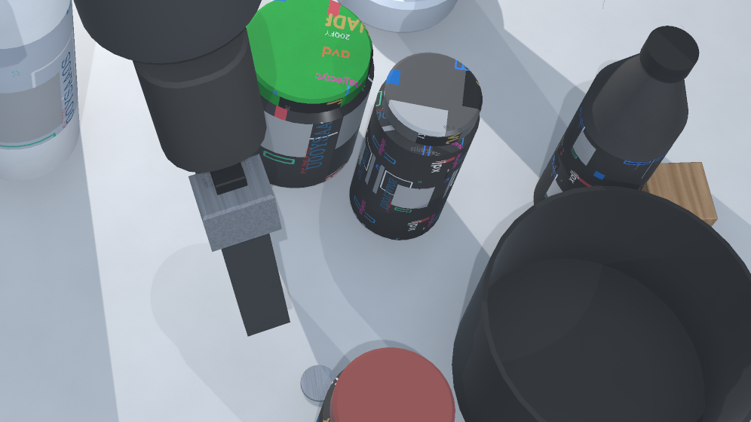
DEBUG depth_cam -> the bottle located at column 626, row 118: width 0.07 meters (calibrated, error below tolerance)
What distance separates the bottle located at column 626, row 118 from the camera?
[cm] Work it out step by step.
Actual size = 7.0 cm, as given
Endpoints: (581, 102), (668, 150)
Size in pixels = √((668 − 581)² + (150 − 102)²) = 99 px
Focal length ≈ 1320 px
Distance from the camera = focal length × actual size ÷ size in pixels = 1320 × 7.0 ÷ 99 = 93.3 cm
